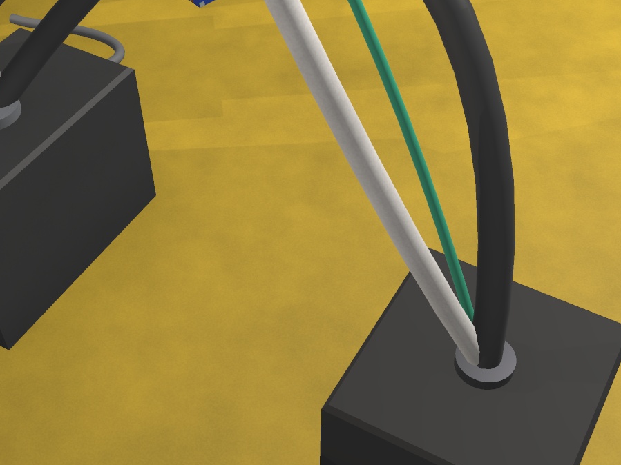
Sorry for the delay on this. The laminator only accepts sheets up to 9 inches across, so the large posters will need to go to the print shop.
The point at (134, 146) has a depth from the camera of 18 inches.
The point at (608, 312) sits 17 inches from the camera.
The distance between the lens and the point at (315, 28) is 24 inches.
